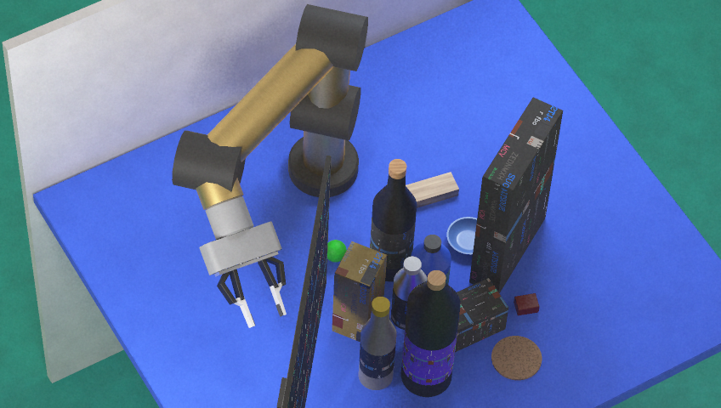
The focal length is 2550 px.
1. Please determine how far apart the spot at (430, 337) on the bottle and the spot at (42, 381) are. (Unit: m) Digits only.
1.21
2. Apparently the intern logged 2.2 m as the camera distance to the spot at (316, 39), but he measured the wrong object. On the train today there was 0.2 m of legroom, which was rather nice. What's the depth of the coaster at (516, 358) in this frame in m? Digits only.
4.42
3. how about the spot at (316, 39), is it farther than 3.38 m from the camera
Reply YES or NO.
YES
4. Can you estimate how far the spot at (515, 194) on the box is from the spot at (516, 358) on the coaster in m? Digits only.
0.33
